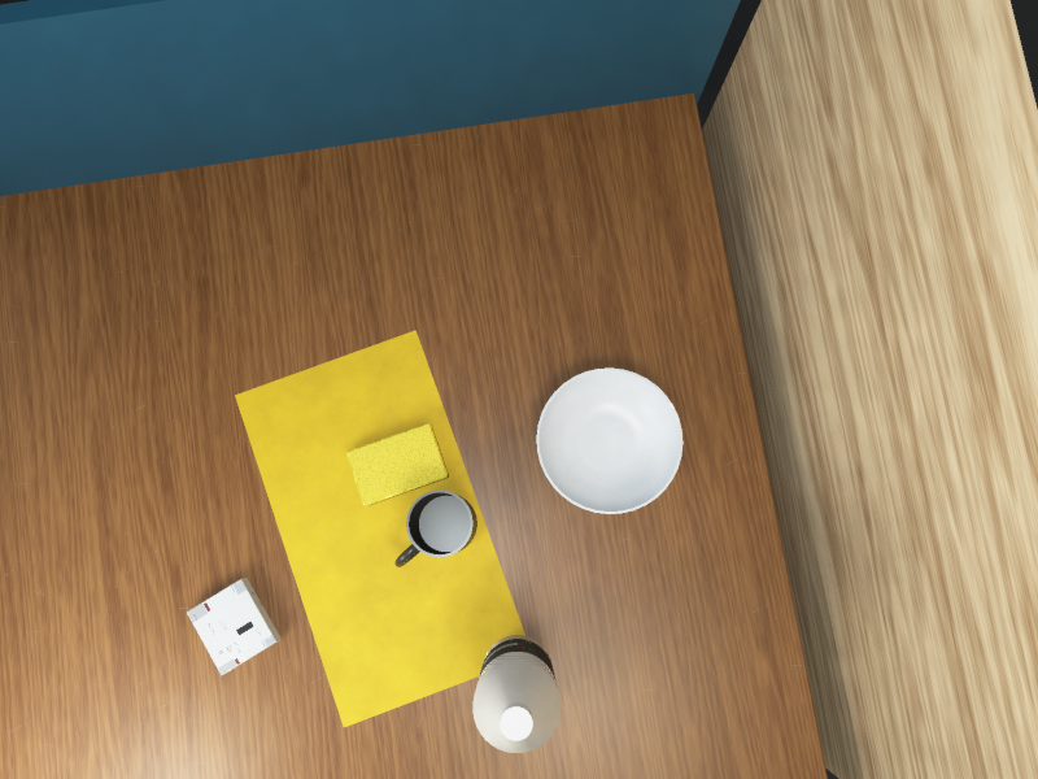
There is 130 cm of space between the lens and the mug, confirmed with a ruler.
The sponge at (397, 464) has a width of 8 cm.
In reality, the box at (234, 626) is 9 cm wide.
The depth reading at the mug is 130 cm.
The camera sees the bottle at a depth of 98 cm.
